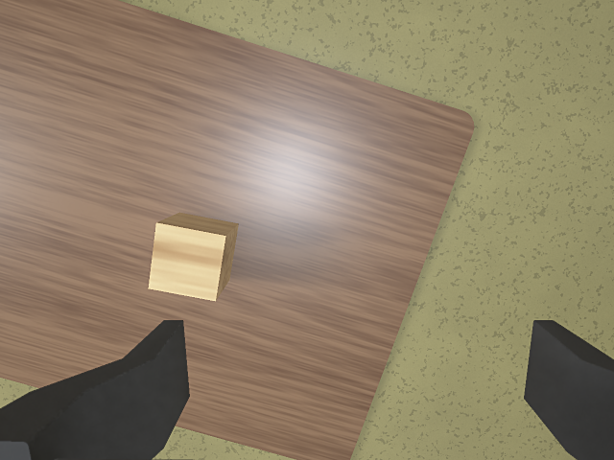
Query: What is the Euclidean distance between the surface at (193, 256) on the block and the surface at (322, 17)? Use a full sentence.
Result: Measured point to point, the surface at (193, 256) on the block and the surface at (322, 17) are 0.145m apart.
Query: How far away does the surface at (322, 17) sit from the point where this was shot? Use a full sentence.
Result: The z-distance from the camera to the surface at (322, 17) is 0.216m.
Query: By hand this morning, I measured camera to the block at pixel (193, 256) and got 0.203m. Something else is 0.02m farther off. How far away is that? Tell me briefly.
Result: That comes to 0.223m.
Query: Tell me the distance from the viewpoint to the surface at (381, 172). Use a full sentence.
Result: The range from the camera to the surface at (381, 172) is 0.228m.
